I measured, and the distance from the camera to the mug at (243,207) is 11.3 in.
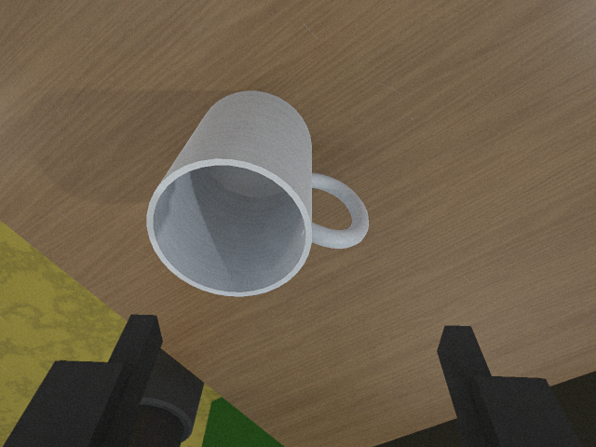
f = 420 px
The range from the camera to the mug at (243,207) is 11.3 in.
